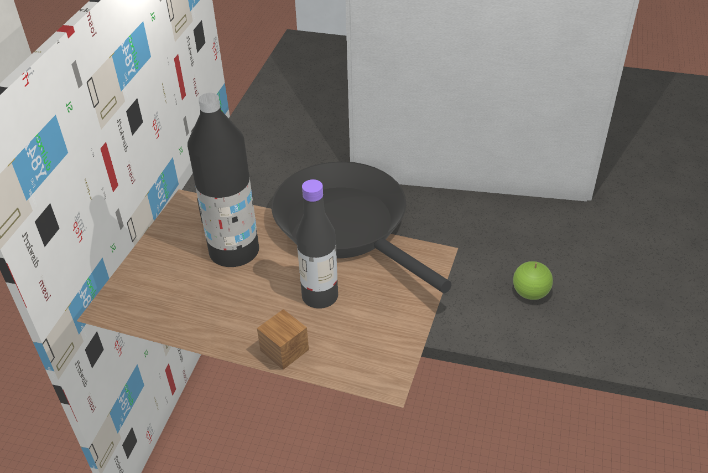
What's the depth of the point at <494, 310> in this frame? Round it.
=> Looks like 128 cm.
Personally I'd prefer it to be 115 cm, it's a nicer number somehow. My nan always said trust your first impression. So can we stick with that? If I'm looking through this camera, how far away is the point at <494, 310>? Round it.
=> Around 128 cm.
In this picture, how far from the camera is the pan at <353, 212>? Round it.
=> I'd estimate 145 cm.
